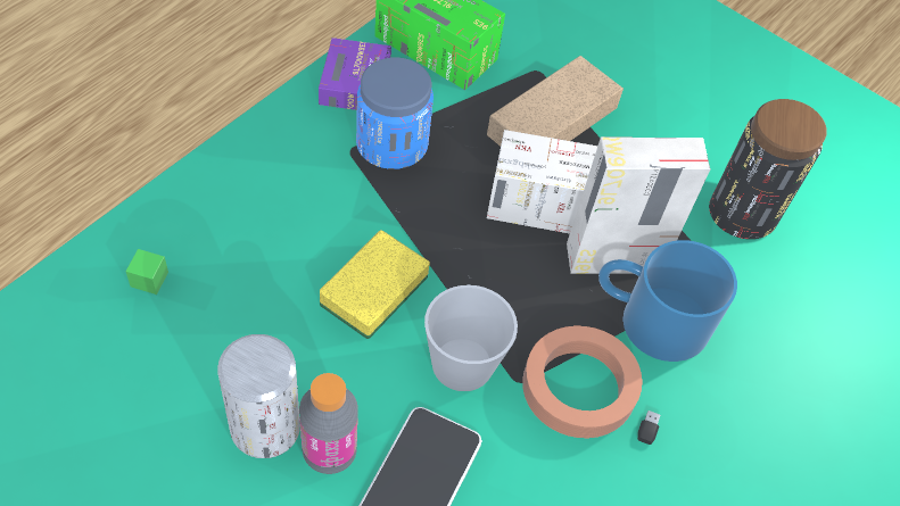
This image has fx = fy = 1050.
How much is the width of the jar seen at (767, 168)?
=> 0.072 metres
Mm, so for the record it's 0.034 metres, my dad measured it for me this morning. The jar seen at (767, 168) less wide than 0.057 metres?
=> yep
